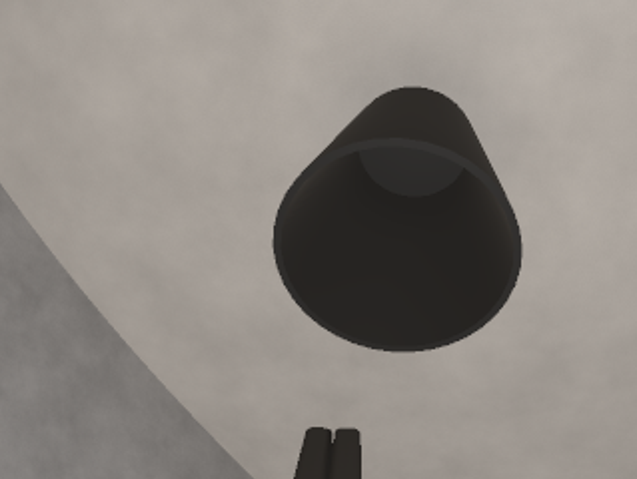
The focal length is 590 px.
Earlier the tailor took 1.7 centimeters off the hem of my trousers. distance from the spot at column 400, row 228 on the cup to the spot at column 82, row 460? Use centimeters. 52.1 centimeters.
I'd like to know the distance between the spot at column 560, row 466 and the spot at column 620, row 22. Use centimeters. 32.4 centimeters.
